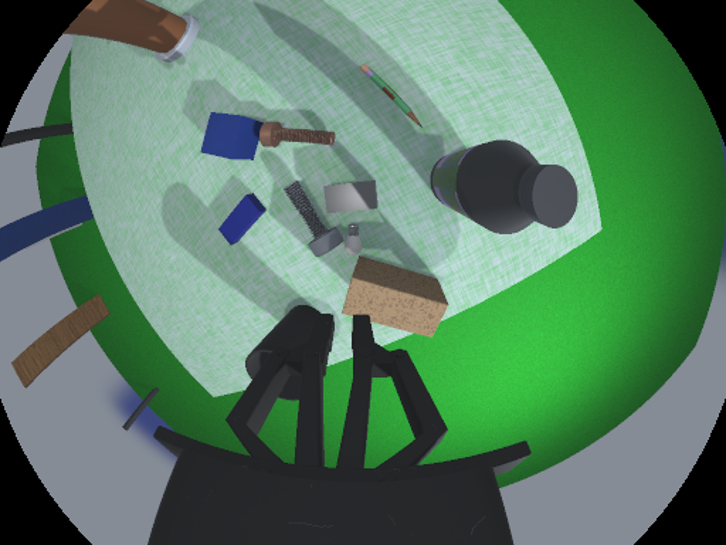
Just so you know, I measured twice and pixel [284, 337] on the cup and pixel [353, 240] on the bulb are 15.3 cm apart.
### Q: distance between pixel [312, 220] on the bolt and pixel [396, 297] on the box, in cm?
It comes to 14.1 centimetres.

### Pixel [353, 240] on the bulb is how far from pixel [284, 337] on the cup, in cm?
Straight line: 15.3 centimetres.

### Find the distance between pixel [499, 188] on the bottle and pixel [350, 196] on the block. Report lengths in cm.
Straight line: 18.1 centimetres.

